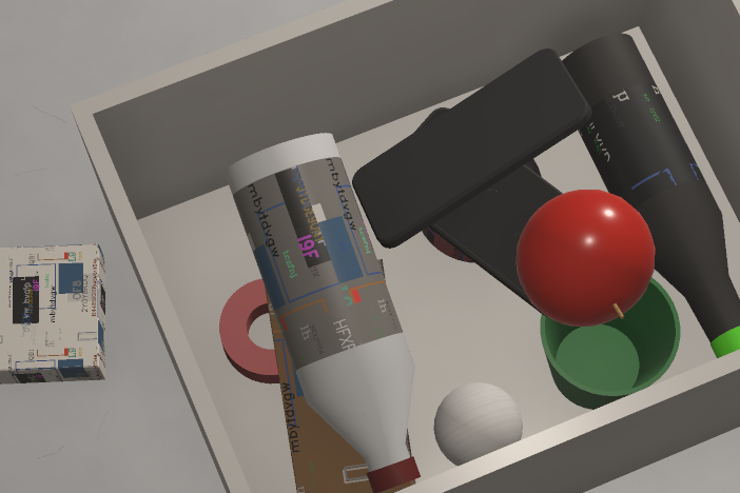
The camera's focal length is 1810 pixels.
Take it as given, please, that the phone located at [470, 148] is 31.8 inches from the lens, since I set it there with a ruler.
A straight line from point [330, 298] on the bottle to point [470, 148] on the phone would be 4 inches long.
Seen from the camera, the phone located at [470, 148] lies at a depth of 31.8 inches.
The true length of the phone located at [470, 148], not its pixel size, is 4.3 inches.
